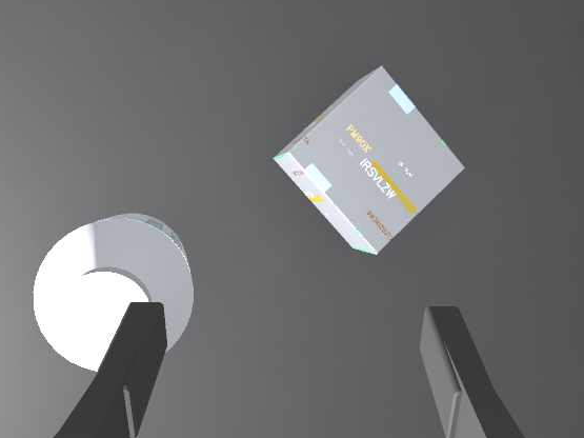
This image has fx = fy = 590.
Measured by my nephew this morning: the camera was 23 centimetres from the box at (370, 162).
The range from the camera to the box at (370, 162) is 23 centimetres.
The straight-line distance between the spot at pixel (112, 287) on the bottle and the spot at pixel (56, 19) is 14.5 centimetres.
